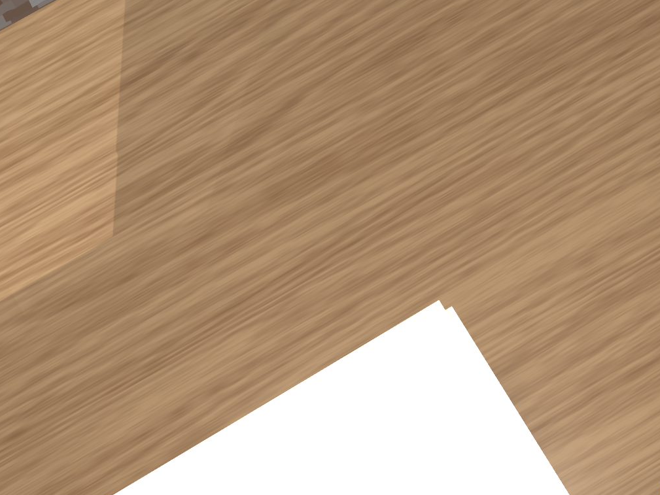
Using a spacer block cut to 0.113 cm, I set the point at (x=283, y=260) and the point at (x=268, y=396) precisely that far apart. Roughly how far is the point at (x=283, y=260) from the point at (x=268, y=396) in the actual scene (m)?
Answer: About 0.113 meters, going by the photo. Is 0.113 cm a typo?
